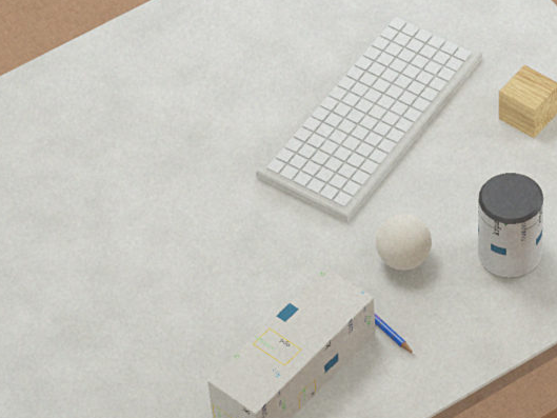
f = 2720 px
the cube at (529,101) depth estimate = 323 centimetres
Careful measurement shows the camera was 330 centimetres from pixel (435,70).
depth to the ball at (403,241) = 309 centimetres
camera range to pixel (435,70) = 330 centimetres
